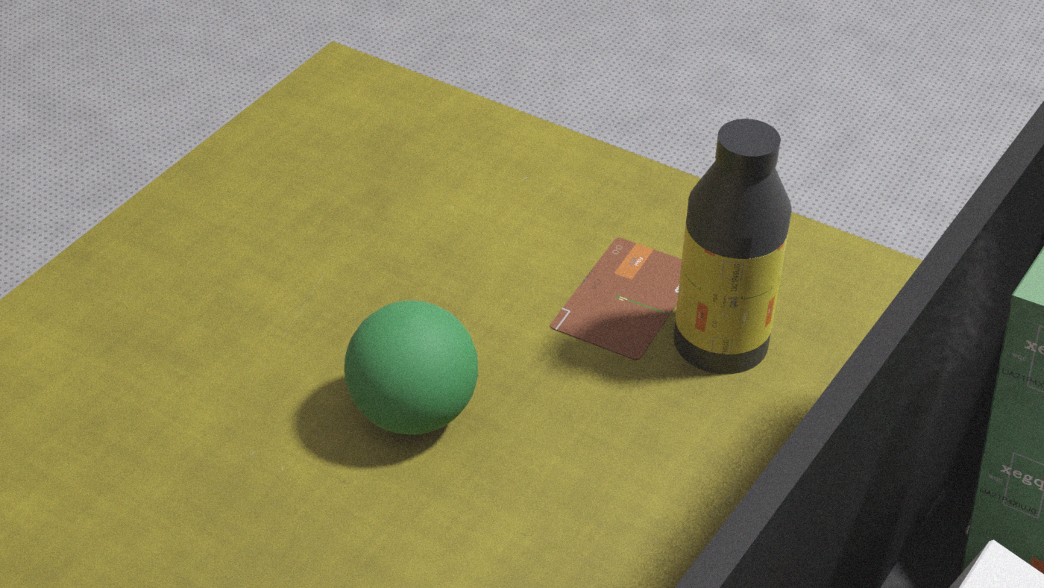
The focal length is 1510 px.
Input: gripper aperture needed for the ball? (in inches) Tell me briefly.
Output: 2.5 inches wide.
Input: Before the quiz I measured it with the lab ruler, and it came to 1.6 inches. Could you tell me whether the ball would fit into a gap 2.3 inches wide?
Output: Yes.
